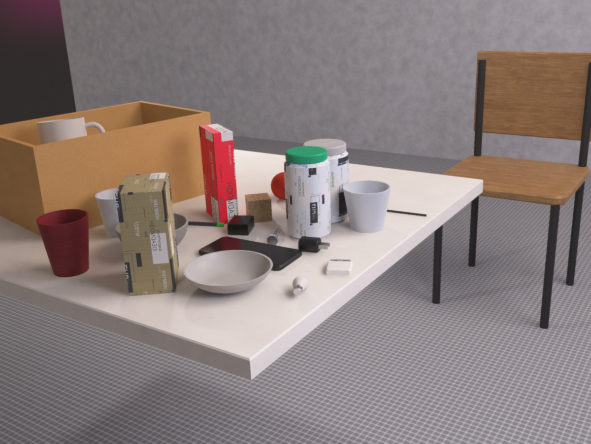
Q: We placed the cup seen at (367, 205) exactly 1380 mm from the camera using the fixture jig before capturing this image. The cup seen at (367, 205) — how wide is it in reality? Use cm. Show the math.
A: Distance = 138.0 cm (from the question)
Opposite edges: (346, 206), (387, 206)
Size in the image = 387 - 346 = 41 px
Focal length ≈ 670 px
True size = distance * size in the image / focal length = 138.0 * 41 / 670 = 8.4 cm
